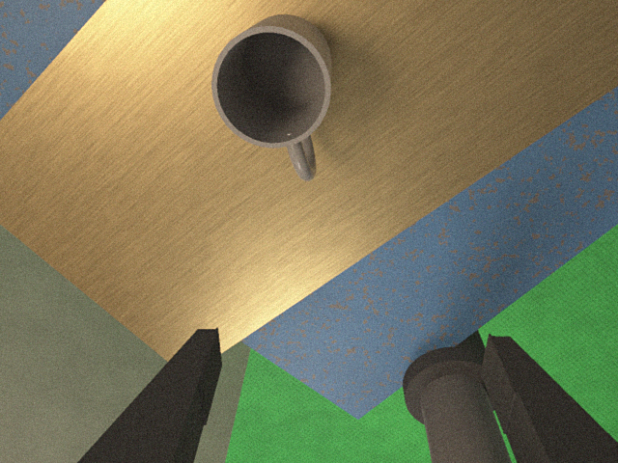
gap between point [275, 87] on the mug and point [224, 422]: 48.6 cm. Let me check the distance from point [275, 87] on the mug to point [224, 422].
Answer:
48.6 cm
